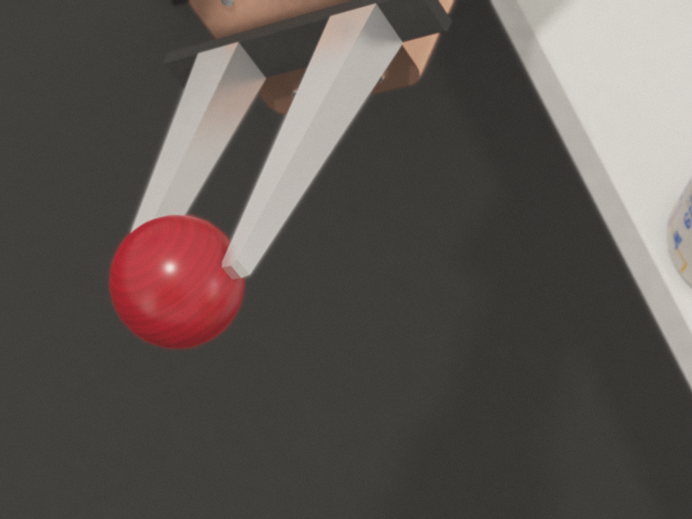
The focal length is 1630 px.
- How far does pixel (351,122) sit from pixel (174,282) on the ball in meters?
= 1.037
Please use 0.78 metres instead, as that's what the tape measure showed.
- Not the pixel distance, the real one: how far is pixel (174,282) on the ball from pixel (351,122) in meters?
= 0.78
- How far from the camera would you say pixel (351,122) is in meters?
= 1.122
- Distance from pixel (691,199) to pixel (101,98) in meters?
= 0.635
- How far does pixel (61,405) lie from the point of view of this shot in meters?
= 1.001
